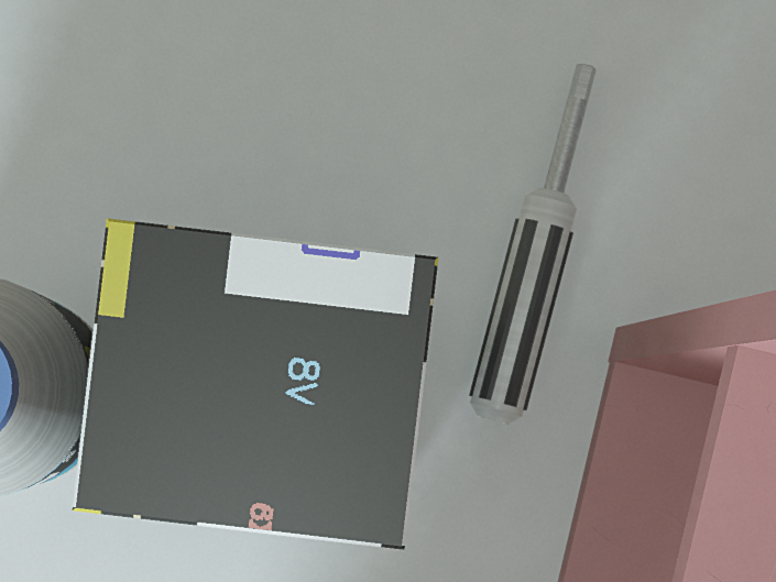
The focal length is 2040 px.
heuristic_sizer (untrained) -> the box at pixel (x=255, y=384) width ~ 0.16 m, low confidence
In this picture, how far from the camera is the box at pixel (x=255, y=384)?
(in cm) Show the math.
Real size: about 7.8 cm
Opposite edges: (89, 364), (420, 403)
Apparent size = sqrt((420 - 89)^2 + (403 - 364)^2) = 333 px
Distance = focal length * real size / apparent size = 2040 * 7.8 / 333 = 47.8 cm
